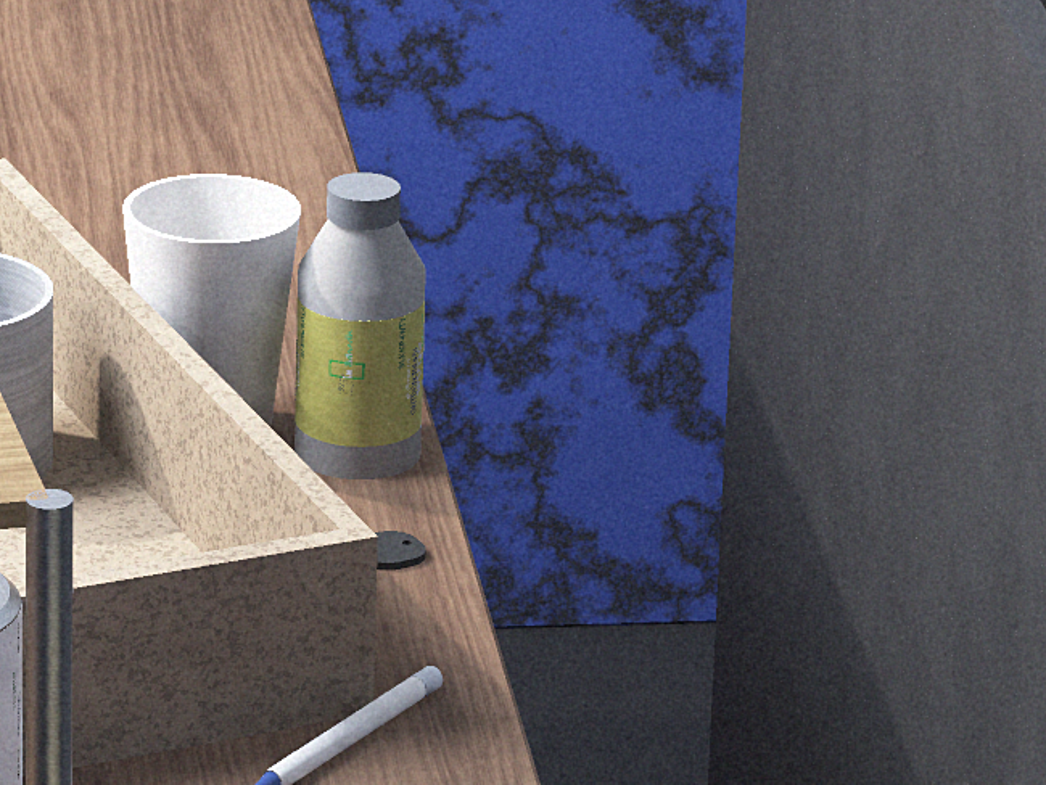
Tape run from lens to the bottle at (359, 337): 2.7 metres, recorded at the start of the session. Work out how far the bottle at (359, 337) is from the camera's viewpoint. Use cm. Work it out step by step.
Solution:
Depth = 270.0 cm (your figure)
So the depth is 270.0 cm.
